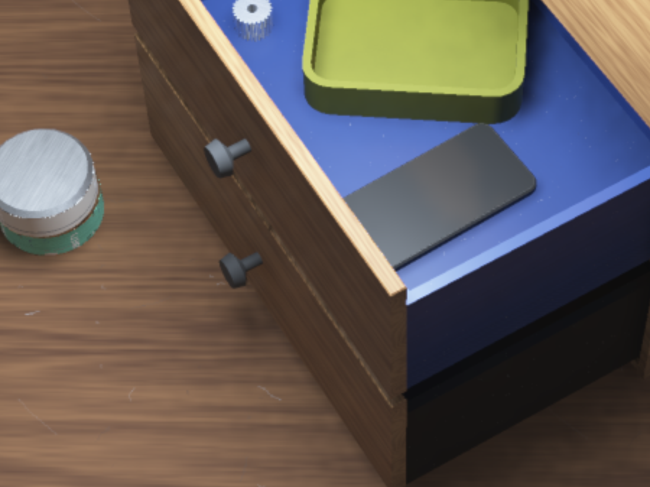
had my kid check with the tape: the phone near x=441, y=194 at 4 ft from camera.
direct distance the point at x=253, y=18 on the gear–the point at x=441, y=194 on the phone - 0.6 ft.
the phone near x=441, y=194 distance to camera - 4 ft.
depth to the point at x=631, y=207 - 3.7 ft.
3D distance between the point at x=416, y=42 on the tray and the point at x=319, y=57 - 0.2 ft.
